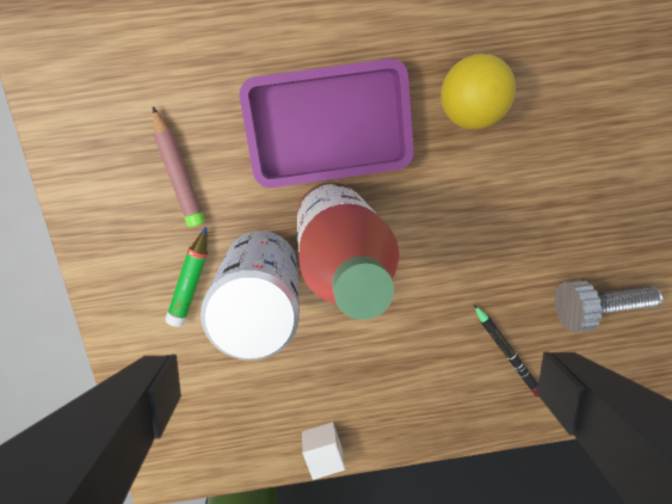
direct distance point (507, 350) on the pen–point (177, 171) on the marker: 35.7 centimetres.
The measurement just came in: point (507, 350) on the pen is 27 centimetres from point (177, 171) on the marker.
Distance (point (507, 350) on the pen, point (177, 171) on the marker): 27 centimetres.
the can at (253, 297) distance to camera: 22 centimetres.
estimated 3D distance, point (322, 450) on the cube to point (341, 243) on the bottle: 20.7 centimetres.
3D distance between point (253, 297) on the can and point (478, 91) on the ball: 16.9 centimetres.
